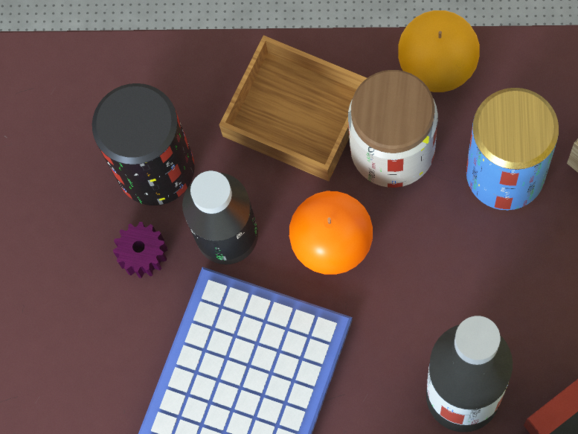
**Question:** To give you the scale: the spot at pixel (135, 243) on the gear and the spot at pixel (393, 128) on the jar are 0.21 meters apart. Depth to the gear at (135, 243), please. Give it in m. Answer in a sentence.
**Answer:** The camera sees the gear at (135, 243) at a depth of 1.17 meters.

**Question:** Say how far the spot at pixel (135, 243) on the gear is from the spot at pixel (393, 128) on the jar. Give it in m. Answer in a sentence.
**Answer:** A string stretched from the spot at pixel (135, 243) on the gear to the spot at pixel (393, 128) on the jar would measure 0.21 meters.

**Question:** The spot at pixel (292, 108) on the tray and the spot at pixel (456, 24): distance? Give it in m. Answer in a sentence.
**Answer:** Measured in 3D, the distance from the spot at pixel (292, 108) on the tray to the spot at pixel (456, 24) is 0.14 meters.

